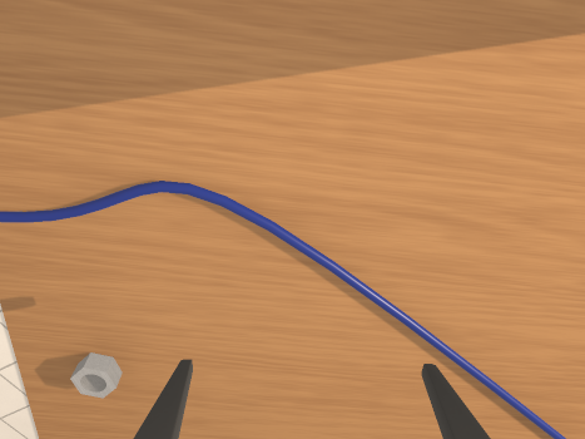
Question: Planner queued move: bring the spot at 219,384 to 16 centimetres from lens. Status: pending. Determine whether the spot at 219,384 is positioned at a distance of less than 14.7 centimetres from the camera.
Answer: no

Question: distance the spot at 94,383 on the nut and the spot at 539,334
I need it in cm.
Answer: 21.9 centimetres

